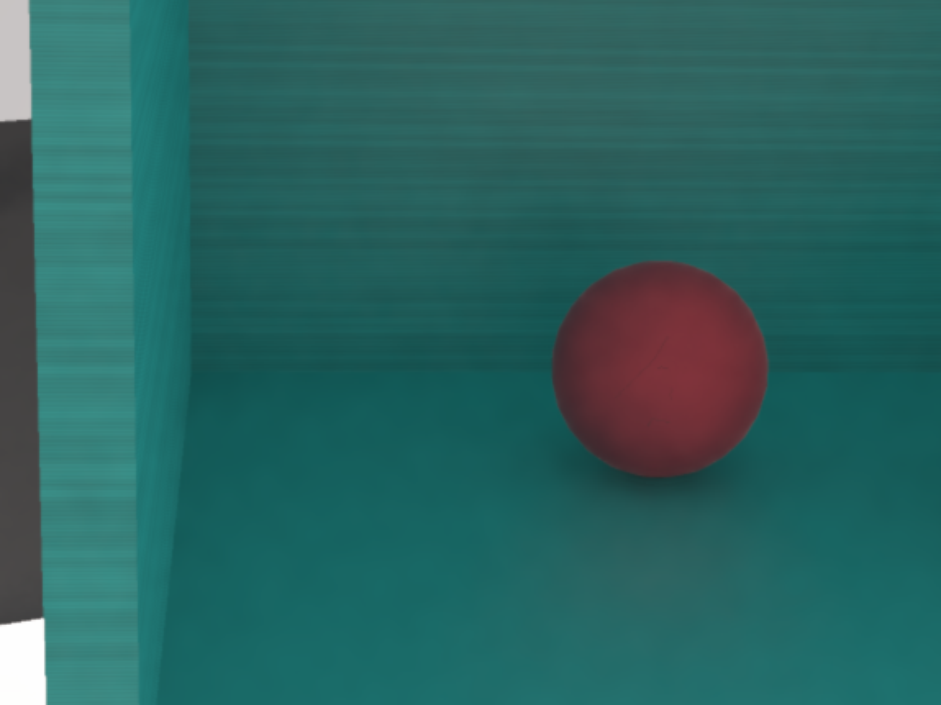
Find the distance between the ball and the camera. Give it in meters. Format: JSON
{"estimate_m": 0.482}
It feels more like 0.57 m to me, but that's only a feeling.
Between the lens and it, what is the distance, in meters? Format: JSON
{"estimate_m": 0.482}
